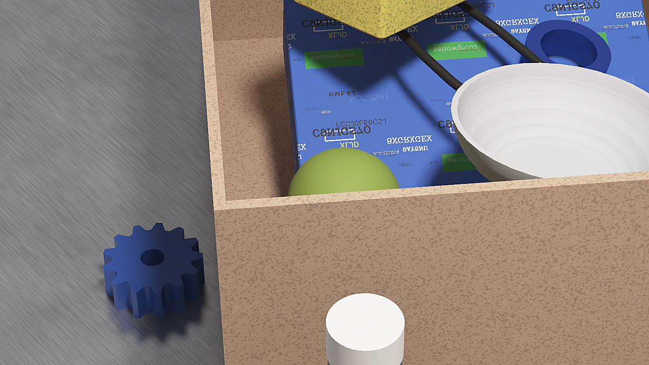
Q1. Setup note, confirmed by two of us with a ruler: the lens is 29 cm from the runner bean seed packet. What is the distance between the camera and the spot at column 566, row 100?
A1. The camera is 89.9 cm from the spot at column 566, row 100.

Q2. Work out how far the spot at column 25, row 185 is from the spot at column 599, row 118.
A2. Approximately 36.9 cm.

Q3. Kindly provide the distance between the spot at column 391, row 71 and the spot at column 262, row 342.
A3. Looks like 24.9 cm.

